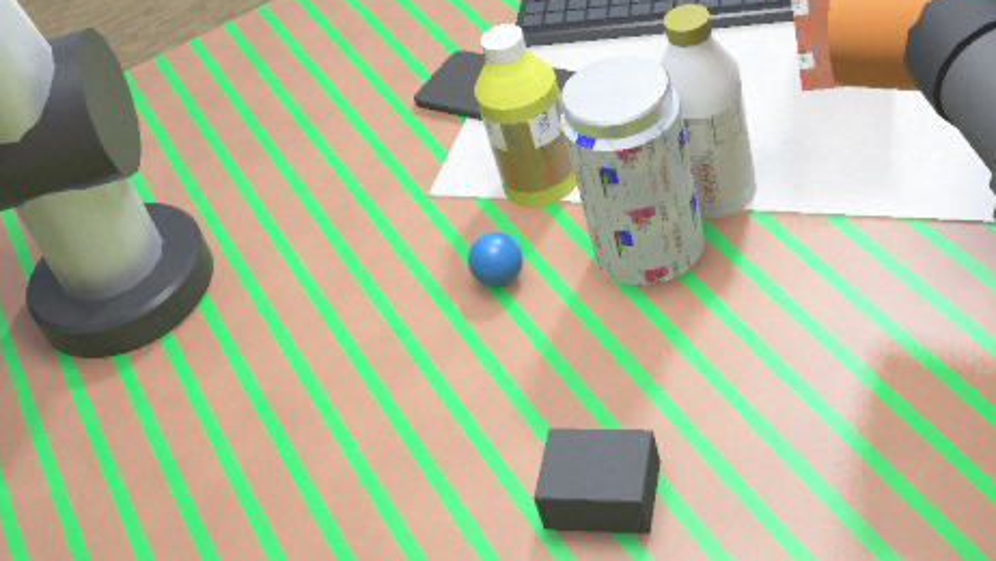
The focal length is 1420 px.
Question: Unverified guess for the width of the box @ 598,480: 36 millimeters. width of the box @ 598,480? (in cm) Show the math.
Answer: Distance: about 84.1 cm
Endpoints: (537, 481), (656, 481)
Apparent size = 656 - 537 = 119 px
True size = distance * apparent size / focal length = 84.1 * 119 / 1420 = 7.0 cm
